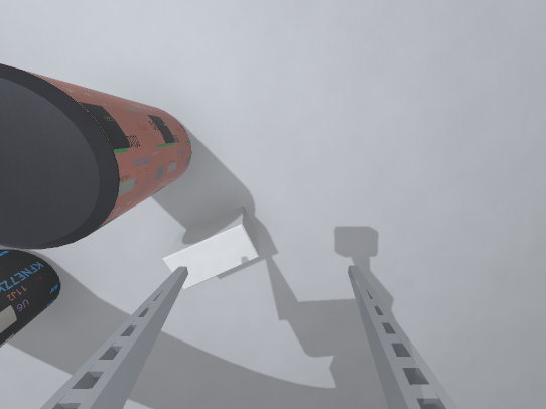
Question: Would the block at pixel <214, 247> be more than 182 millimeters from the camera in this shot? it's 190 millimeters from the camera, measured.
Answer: yes

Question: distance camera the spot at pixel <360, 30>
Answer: about 194 millimeters

